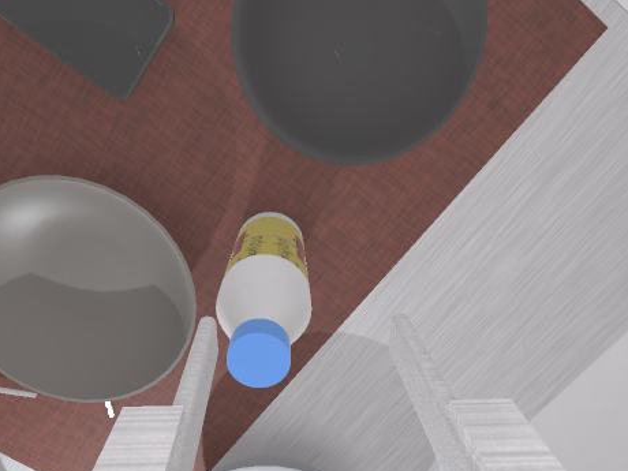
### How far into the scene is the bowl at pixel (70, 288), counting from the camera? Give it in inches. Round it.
About 14 in.

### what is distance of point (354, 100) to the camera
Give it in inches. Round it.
About 12 in.

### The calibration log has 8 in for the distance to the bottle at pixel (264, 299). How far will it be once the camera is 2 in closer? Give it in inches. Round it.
6 in.

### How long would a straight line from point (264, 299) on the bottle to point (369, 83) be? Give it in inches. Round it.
About 7 in.

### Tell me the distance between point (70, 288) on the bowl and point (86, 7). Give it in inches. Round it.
About 8 in.

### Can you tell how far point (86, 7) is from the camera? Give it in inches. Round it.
About 10 in.

